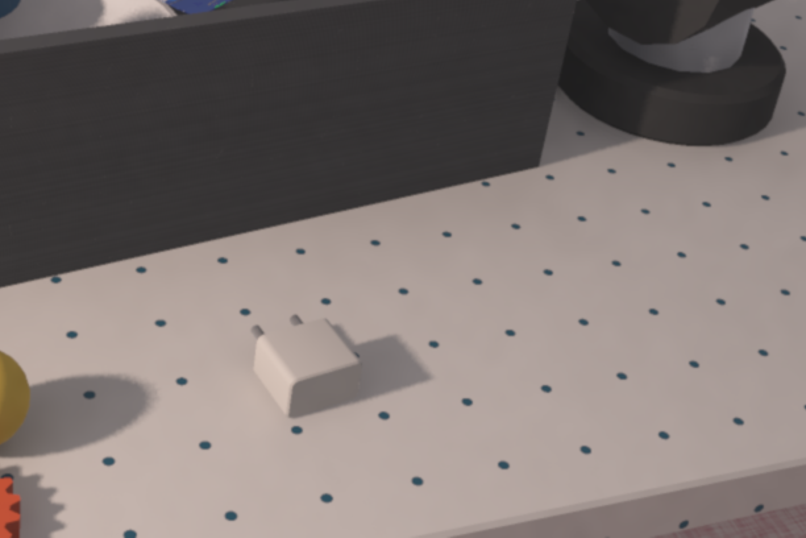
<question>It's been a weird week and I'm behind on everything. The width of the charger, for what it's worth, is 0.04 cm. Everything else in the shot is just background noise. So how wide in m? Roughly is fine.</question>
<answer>It looks closer to 0.04 metres, so I'd double-check that 0.04 cm.</answer>
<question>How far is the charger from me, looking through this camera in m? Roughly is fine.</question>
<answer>0.61 metres</answer>
